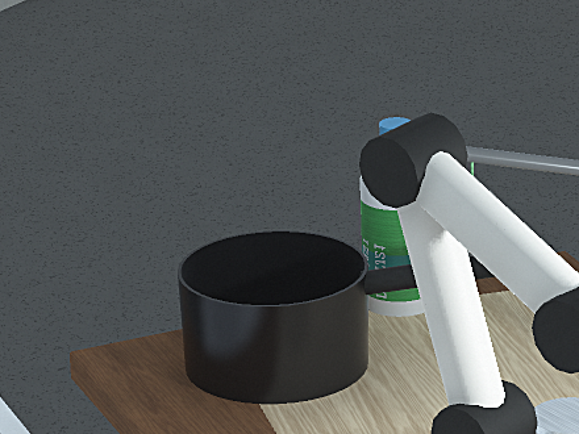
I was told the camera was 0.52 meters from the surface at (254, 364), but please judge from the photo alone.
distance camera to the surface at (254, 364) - 3.18 meters
